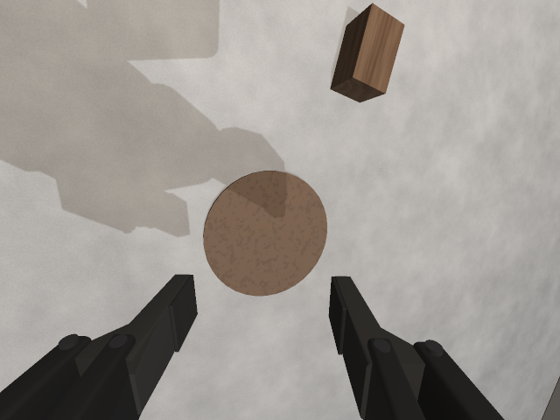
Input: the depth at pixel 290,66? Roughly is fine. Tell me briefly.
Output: Roughly 7 inches from the viewpoint.
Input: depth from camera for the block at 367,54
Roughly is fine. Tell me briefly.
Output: Around 6 inches.
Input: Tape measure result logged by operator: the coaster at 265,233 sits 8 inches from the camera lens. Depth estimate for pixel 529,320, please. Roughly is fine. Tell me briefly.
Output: The depth is 16 inches.
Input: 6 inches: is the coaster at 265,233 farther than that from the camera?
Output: Yes.
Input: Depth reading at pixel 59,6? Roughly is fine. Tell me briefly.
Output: Depth: 5 inches.
